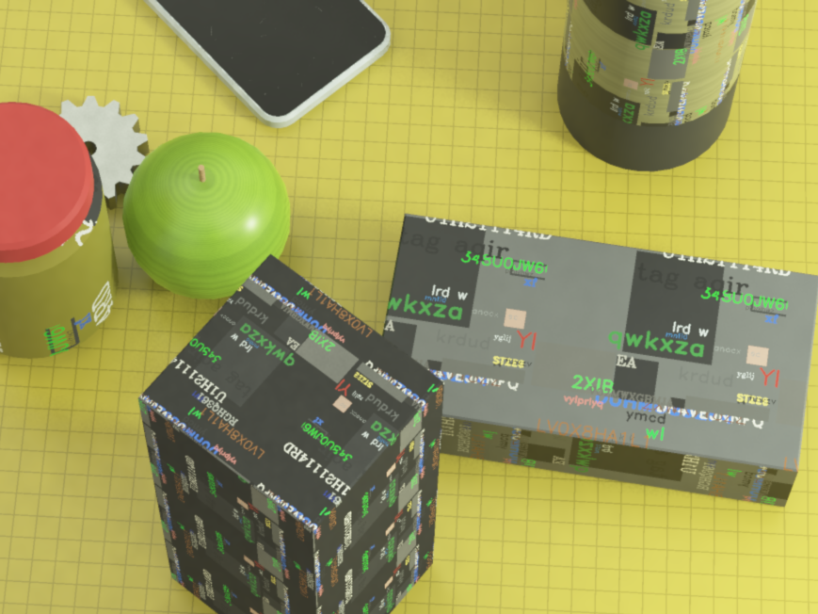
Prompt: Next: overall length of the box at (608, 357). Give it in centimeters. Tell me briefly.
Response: The longest visible dimension of the box at (608, 357) is 17.2cm.

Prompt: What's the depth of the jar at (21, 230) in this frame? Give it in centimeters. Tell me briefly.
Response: The camera depth at the jar at (21, 230) is 108.6cm.

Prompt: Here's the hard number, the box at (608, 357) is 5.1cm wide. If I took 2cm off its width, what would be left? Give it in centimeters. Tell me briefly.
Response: That would be 3.1cm.

